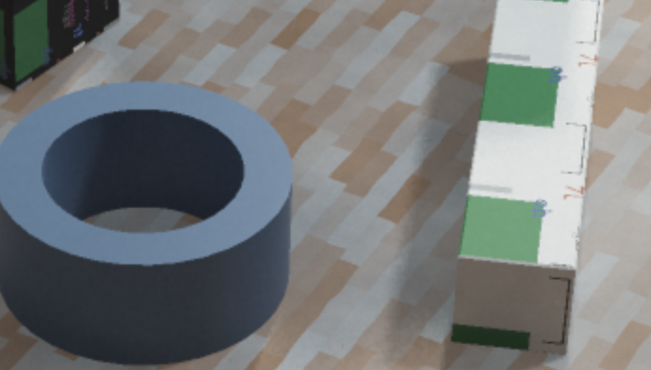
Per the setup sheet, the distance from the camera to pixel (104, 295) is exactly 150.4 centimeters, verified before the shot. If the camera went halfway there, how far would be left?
75.2 centimeters

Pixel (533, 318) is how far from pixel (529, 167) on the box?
8.8 centimeters

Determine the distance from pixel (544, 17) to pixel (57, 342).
34.8 centimeters

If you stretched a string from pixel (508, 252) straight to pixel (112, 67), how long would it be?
32.1 centimeters

